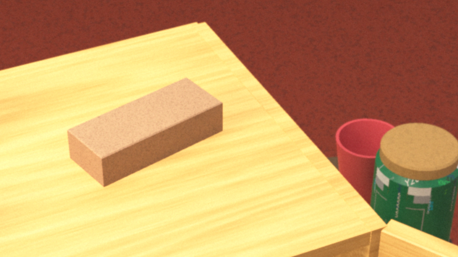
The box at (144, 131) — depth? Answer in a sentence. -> In camera coordinates, the box at (144, 131) has a depth of 0.77 metres.
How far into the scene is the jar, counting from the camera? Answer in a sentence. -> In camera coordinates, the jar has a depth of 1.079 metres.
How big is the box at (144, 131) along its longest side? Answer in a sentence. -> The overall length of the box at (144, 131) works out to 0.108 metres.
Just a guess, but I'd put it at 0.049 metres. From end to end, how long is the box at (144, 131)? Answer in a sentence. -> The true length of the box at (144, 131), not its pixel size, is 0.108 metres.
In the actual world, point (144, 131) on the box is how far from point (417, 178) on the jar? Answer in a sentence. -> The direct distance between point (144, 131) on the box and point (417, 178) on the jar works out to 0.396 metres.
